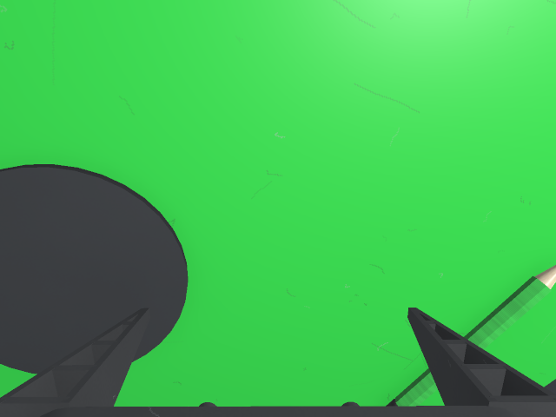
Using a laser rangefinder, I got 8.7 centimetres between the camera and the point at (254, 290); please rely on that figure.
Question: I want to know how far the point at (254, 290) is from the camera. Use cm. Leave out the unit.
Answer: 8.7

